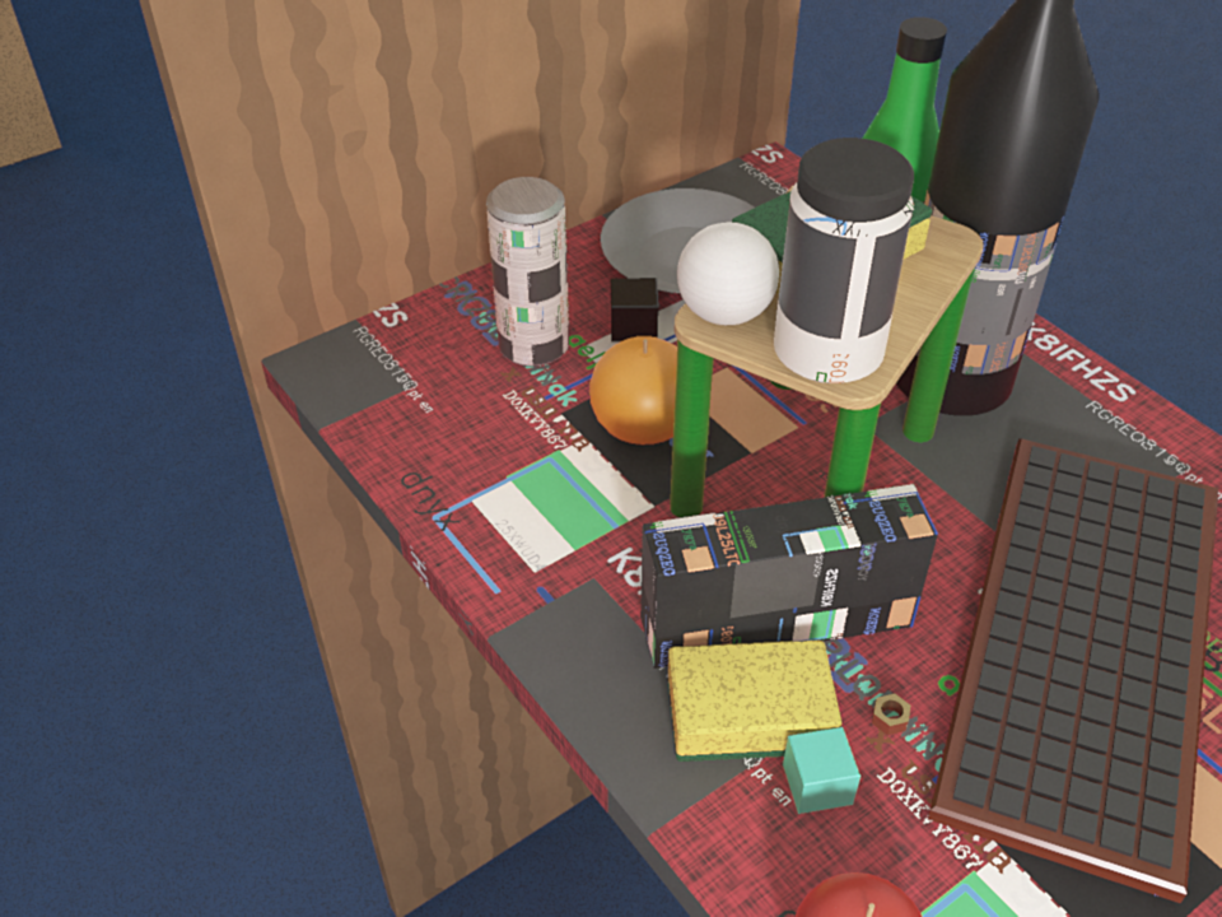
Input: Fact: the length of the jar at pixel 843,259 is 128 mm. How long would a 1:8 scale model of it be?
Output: 16 mm.
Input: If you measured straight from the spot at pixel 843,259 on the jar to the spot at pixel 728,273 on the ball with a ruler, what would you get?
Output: 78 mm.
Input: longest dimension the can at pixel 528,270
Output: 139 mm.
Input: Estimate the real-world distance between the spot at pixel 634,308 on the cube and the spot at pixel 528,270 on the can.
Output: 99 mm.
